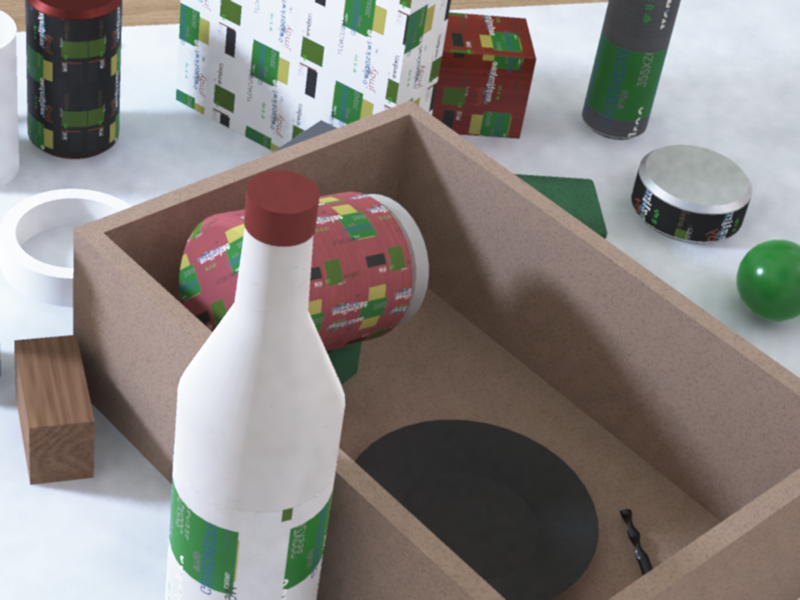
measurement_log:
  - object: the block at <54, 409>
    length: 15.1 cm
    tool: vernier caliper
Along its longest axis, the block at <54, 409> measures 15.1 cm.
